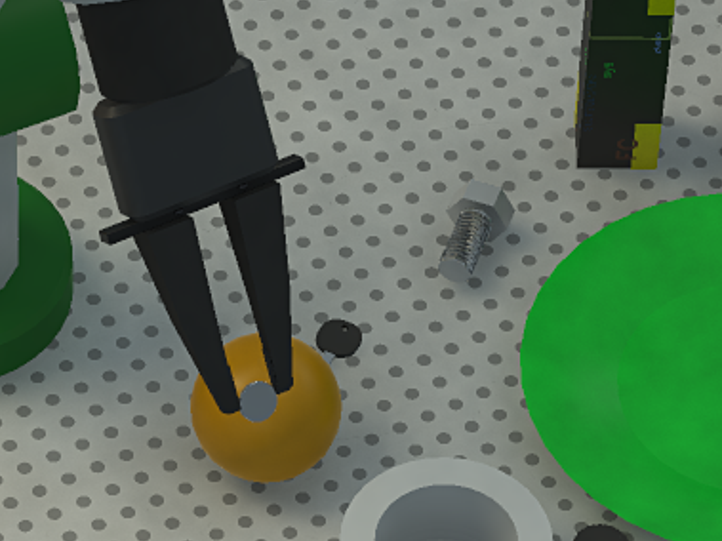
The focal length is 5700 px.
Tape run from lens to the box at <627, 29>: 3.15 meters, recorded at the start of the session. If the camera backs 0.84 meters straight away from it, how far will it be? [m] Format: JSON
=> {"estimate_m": 3.99}
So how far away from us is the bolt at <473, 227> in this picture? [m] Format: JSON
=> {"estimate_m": 3.18}
